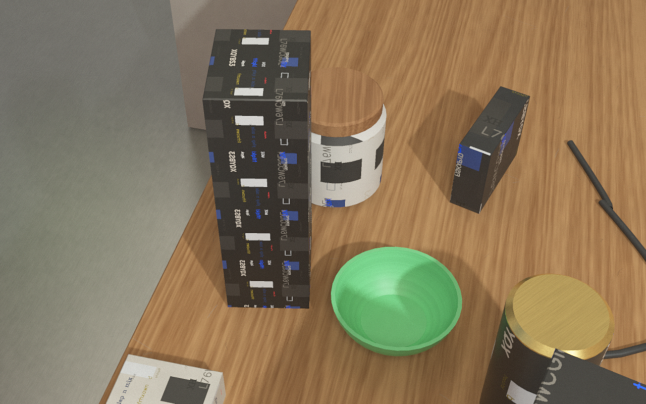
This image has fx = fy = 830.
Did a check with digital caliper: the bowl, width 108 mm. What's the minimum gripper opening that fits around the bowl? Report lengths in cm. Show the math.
True size: about 10.8 cm (as stated)
So the width is 10.8 cm.
